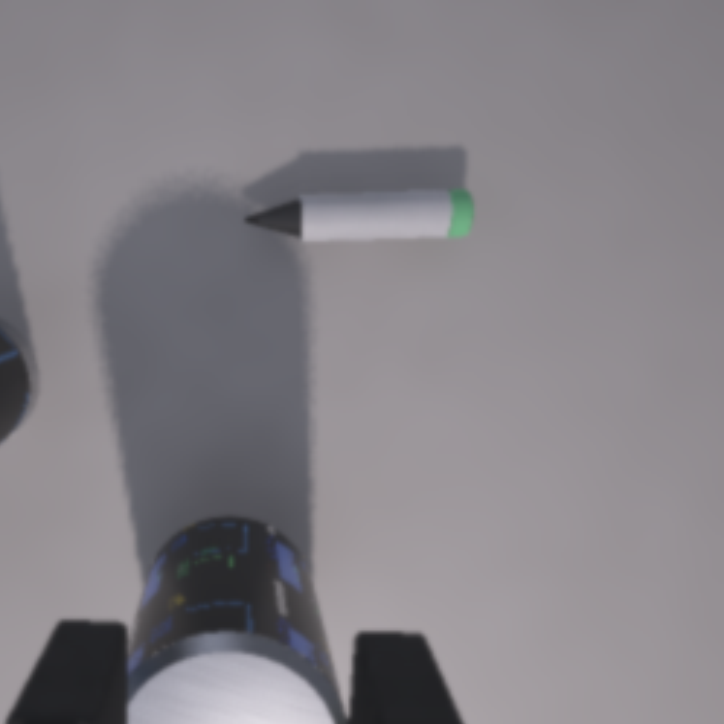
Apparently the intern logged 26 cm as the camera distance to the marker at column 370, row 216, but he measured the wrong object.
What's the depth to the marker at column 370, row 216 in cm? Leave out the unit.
28.7
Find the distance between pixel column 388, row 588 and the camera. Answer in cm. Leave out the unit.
32.7
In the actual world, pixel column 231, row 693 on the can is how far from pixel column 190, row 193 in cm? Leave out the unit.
18.7
